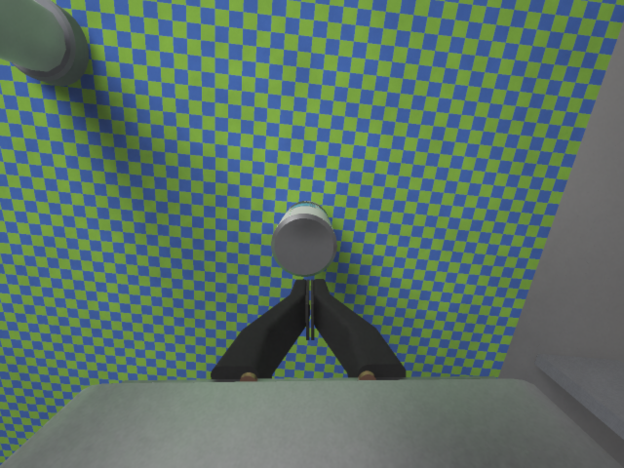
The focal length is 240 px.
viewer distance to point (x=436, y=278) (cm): 37
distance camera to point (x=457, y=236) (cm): 36
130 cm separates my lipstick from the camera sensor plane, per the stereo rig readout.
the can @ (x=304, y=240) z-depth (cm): 23
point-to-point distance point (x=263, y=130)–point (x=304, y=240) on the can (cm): 18
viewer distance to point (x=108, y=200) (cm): 34
